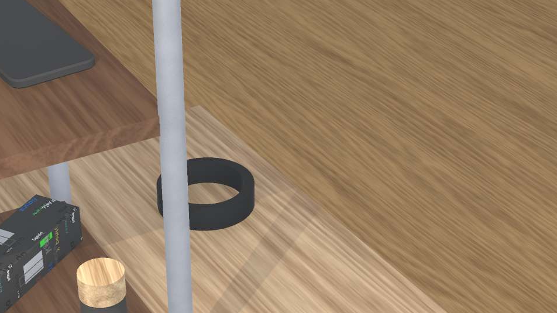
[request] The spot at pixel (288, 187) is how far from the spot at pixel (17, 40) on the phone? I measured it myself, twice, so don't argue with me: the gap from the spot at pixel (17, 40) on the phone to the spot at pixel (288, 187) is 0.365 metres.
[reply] 0.365 metres.
